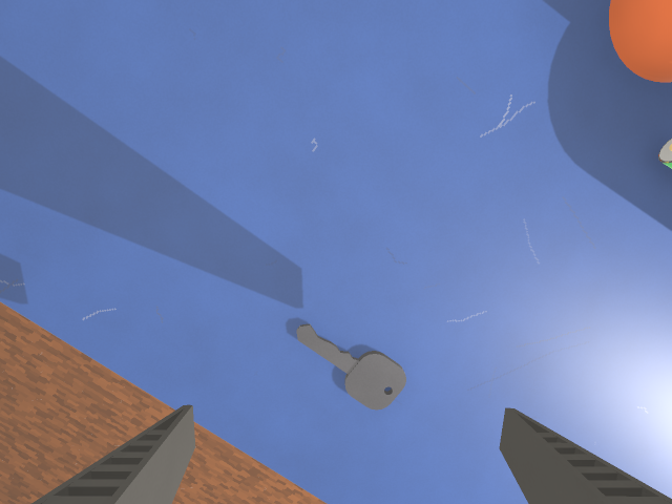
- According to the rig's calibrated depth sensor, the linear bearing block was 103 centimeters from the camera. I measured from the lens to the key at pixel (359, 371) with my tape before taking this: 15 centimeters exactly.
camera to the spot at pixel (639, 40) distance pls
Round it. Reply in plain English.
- Depth: 12 centimeters.
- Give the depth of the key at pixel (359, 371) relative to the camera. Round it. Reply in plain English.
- It's 15 centimeters.
